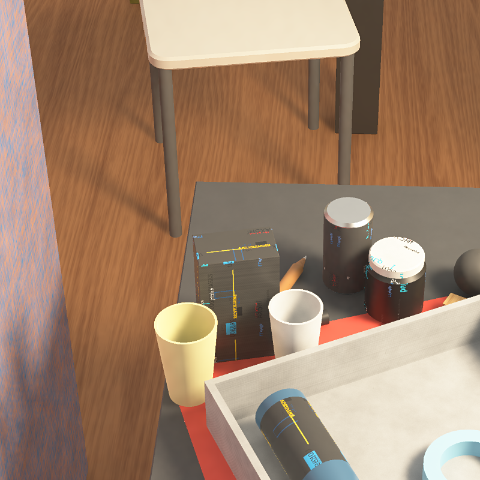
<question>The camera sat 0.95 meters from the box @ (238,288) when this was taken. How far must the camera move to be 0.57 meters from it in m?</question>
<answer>0.38 meters</answer>
